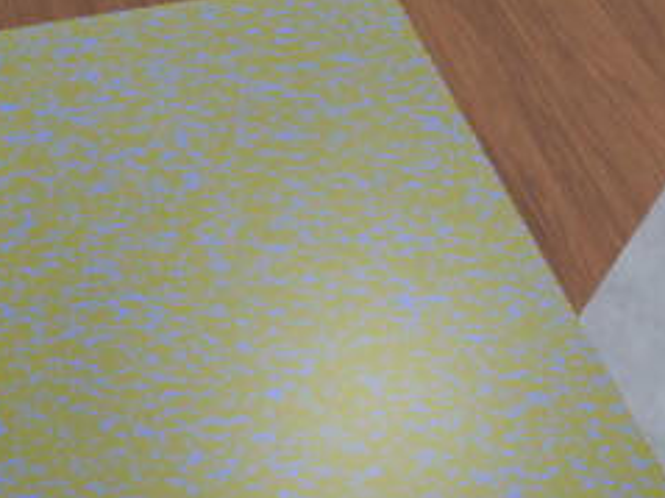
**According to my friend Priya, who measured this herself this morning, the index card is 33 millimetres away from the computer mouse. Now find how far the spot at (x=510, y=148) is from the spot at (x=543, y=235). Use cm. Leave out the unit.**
17.2

